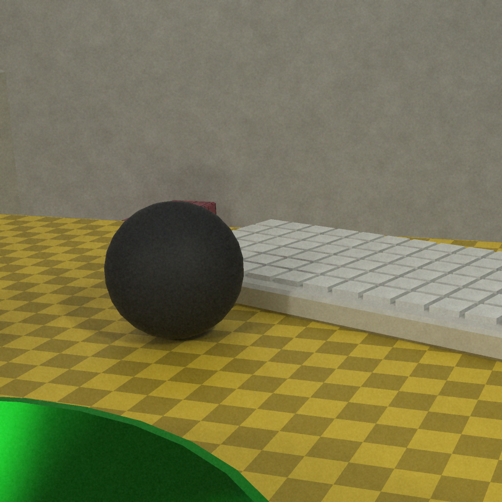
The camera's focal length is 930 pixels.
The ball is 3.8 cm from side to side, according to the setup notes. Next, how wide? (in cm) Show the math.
Actual span = 3.8 cm, as given
Answer: 3.8 cm
